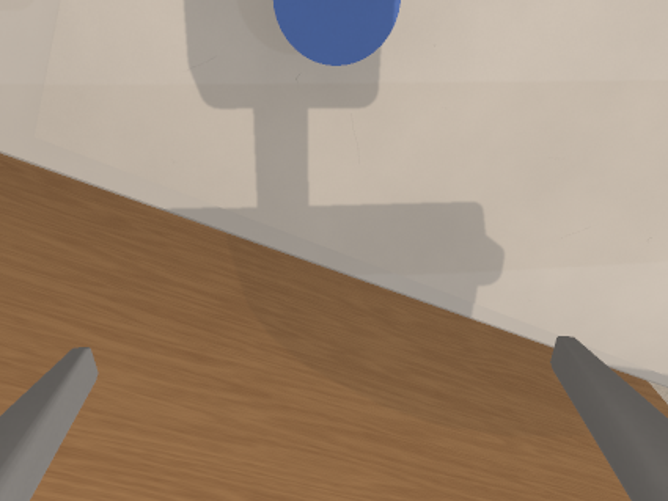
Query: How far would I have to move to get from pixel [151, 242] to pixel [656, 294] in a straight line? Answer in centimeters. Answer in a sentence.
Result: Going straight from pixel [151, 242] to pixel [656, 294] covers 55.1 centimeters.
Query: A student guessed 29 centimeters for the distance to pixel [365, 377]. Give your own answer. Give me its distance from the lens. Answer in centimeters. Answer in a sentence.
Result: The depth of pixel [365, 377] is 58.7 centimeters.
